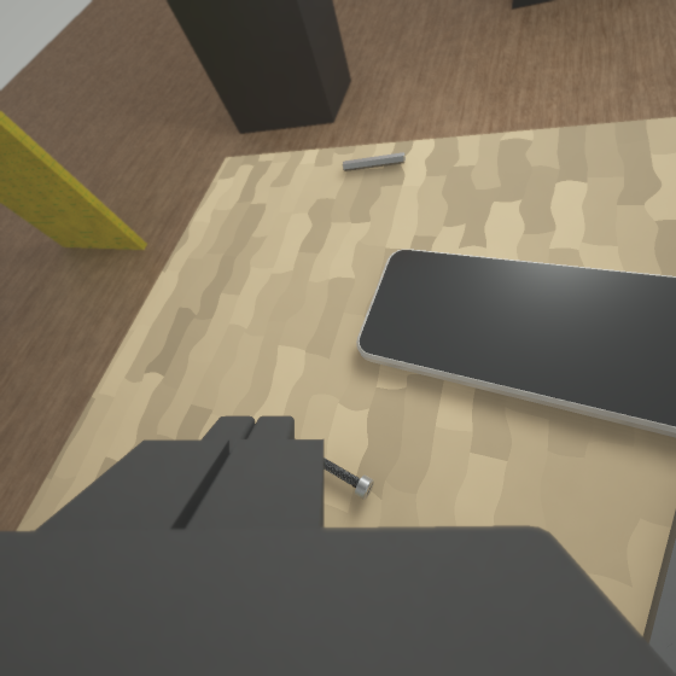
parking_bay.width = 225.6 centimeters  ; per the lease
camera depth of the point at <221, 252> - 26.8 centimeters.
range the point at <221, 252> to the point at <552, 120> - 138.8 centimeters.
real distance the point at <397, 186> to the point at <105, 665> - 26.2 centimeters.
